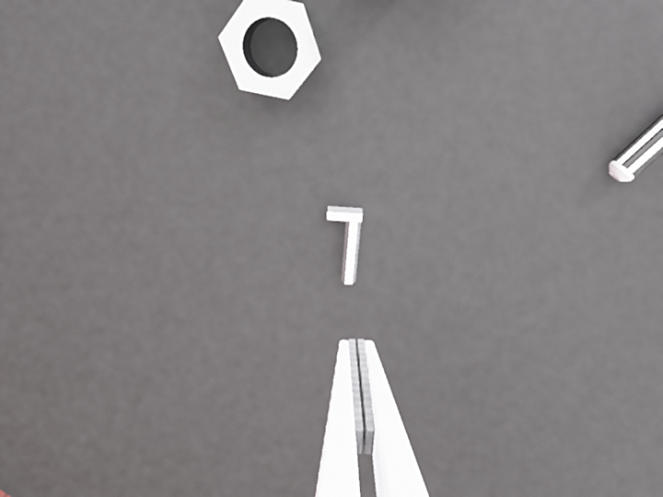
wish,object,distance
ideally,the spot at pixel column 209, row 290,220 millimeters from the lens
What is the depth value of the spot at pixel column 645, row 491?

332 millimeters

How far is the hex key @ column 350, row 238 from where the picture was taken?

244 millimeters

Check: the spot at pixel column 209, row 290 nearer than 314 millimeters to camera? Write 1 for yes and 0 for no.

1

